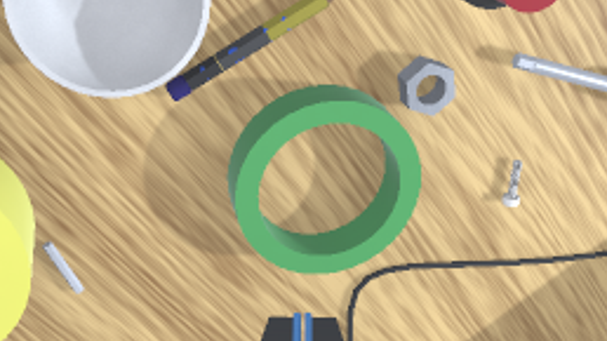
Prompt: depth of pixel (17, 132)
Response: Approx. 39.2 centimetres.

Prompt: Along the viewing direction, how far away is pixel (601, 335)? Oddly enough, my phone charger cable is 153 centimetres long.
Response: Approx. 54.7 centimetres.

